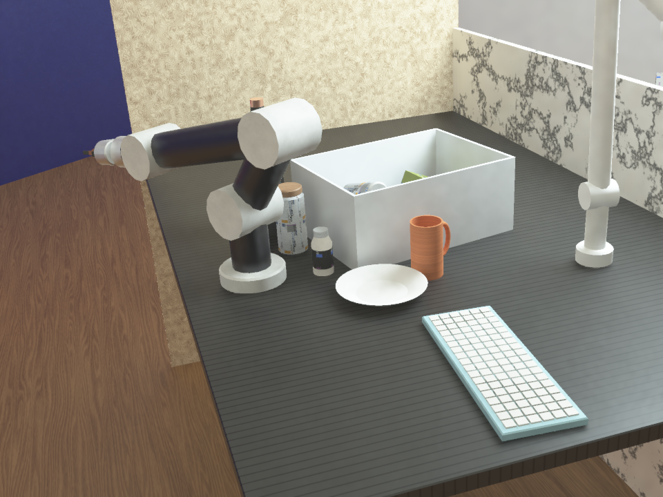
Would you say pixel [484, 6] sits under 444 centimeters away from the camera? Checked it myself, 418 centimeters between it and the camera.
Yes
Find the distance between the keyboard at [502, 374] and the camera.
That's 105 centimeters.
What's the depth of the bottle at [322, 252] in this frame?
The depth is 136 centimeters.
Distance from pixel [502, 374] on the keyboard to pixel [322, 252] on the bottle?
It comes to 43 centimeters.
